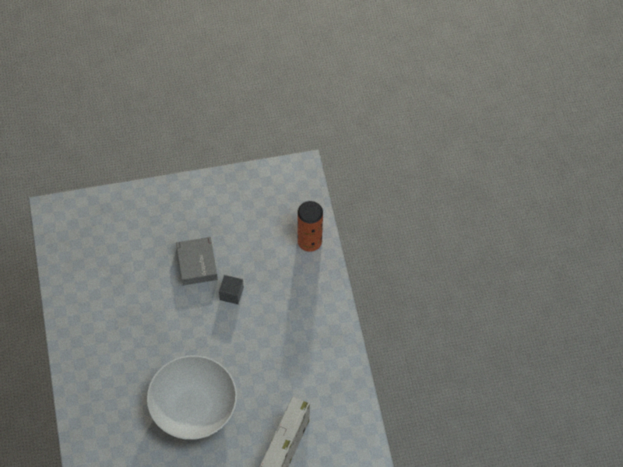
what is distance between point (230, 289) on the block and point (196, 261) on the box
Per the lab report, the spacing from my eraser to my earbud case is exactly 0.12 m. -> 0.1 m
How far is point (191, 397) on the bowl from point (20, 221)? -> 1.16 m
